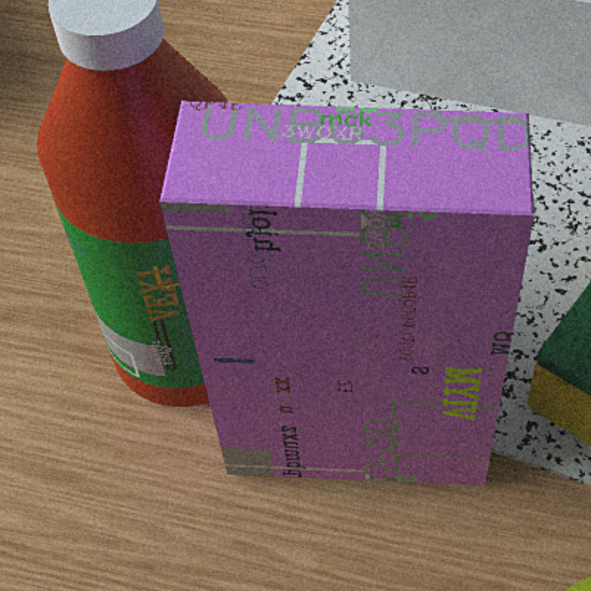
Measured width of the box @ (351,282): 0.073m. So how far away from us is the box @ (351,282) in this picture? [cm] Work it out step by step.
Real size = 7.3 cm (your figure)
Endpoints: (181, 287), (517, 299)
Size in pixels = √((517 - 181)² + (299 - 287)²) = 336 px
Focal length ≈ 1090 px
Distance = focal length · real size / size in pixels = 1090 · 7.3 / 336 = 23.7 cm
